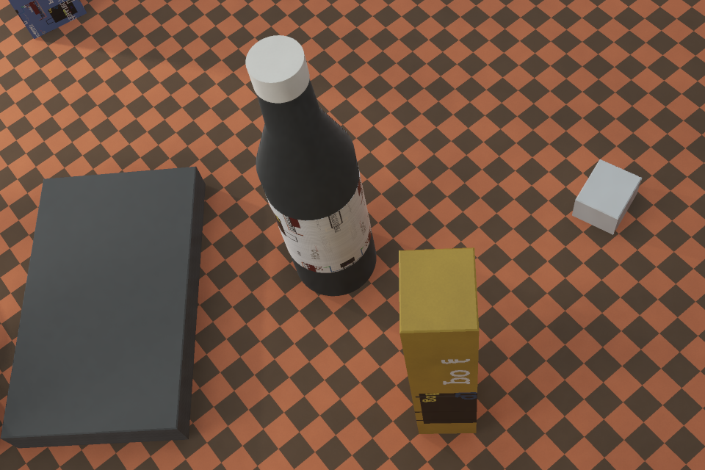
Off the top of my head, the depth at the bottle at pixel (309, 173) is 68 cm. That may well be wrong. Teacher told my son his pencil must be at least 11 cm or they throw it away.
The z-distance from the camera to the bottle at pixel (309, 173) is 49.7 cm.
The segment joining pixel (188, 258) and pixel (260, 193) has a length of 8.4 cm.
